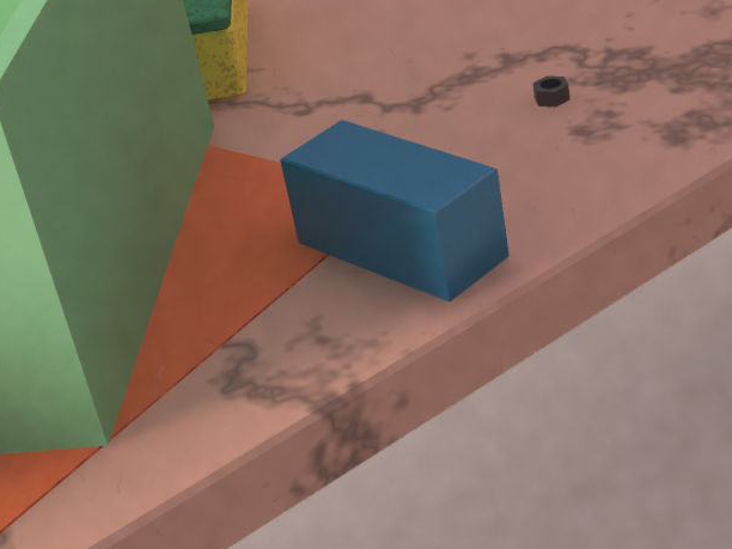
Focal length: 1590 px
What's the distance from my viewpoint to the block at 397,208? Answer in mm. The block at 397,208 sits about 511 mm away.
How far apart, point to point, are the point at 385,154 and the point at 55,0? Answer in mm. The distance is about 121 mm.
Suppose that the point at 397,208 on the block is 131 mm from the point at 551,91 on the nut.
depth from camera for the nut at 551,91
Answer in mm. The depth is 615 mm.
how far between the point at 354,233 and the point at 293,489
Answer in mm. It comes to 95 mm.
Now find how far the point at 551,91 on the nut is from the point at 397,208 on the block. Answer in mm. 131 mm
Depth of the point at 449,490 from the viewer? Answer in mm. 1473 mm.
